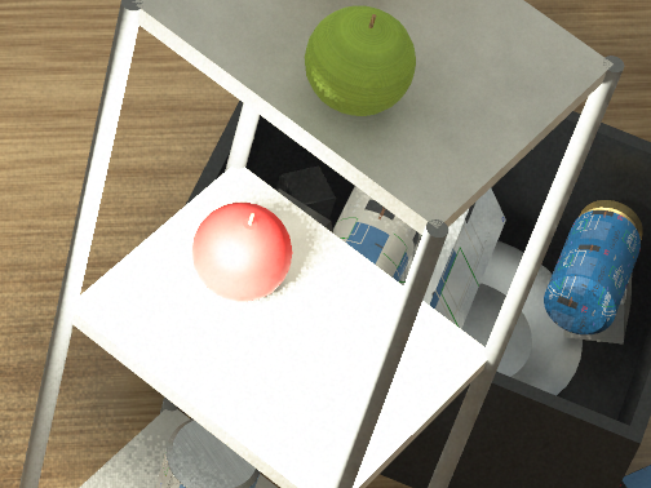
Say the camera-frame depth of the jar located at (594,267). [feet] 7.8 feet.
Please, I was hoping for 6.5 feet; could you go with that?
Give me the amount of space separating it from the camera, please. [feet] 7.8 feet.
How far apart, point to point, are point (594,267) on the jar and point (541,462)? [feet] 0.6 feet.
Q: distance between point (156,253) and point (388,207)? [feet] 1.2 feet.
